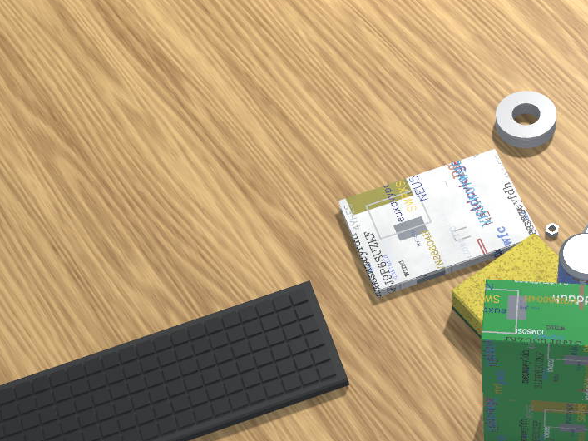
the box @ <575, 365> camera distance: 1173 mm
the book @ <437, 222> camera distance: 1473 mm
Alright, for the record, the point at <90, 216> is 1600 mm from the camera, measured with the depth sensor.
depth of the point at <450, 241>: 1499 mm
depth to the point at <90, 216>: 1600 mm
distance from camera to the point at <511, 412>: 1300 mm
